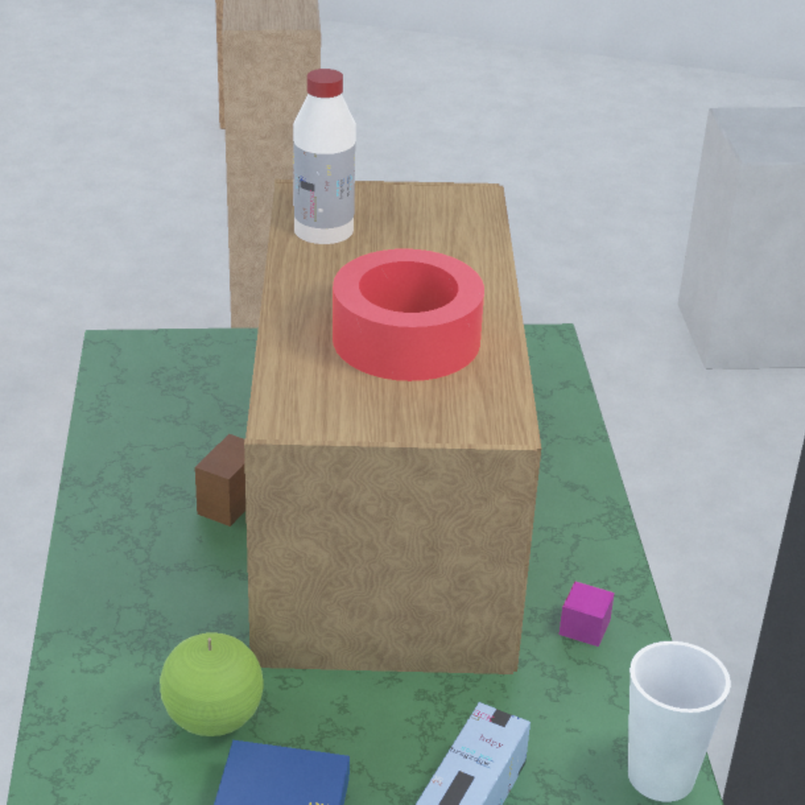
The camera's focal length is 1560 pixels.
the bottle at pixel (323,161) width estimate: 4.9cm
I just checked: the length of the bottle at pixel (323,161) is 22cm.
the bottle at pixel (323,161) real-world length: 22cm
